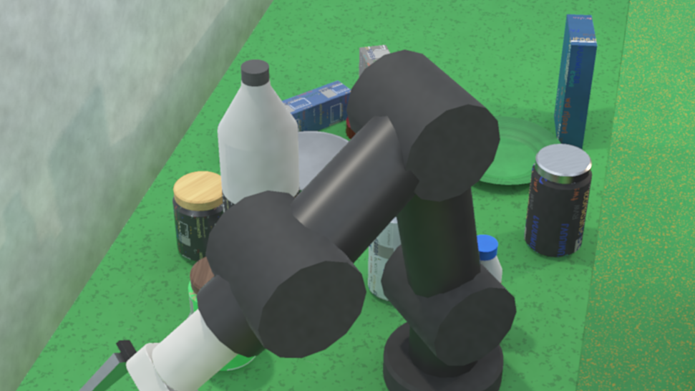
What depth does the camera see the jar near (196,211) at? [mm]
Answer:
1438 mm
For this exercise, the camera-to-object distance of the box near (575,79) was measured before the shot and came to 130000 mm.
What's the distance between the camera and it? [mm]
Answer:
That 130000 mm doesn't fit this picture. I'd estimate 1620 mm.
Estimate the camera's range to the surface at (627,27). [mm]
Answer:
3567 mm
